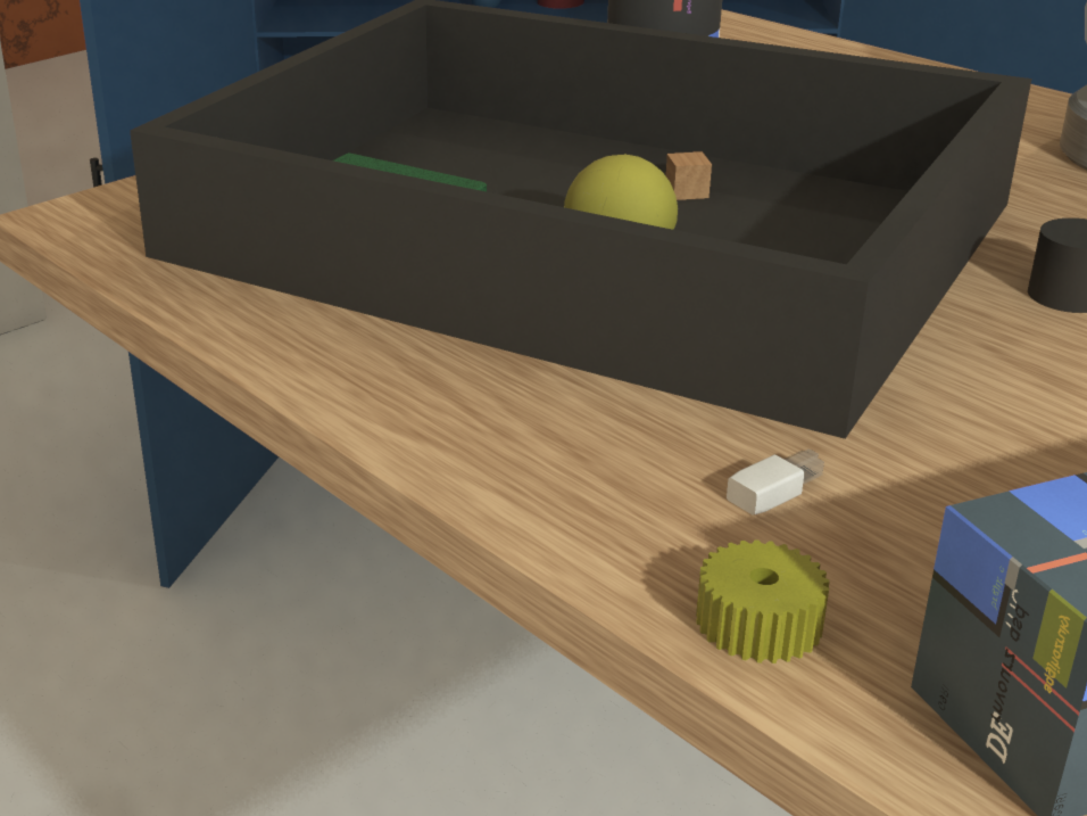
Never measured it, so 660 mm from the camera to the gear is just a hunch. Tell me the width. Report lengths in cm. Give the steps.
Depth ≈ 51.0 cm
Edge pixels: (699, 595), (825, 607)
Apparent size = sqrt((825 - 699)^2 + (607 - 595)^2) = 127 px
Focal length ≈ 1460 px
True size = depth * apparent size / focal length = 51.0 * 127 / 1460 = 4.4 cm
